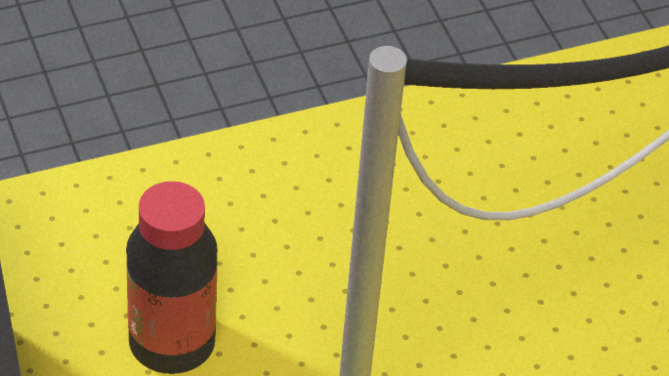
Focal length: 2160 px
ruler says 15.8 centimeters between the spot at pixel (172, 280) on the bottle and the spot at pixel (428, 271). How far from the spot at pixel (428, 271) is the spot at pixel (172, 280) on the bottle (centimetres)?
15.8
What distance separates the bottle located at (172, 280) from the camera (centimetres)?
97.9
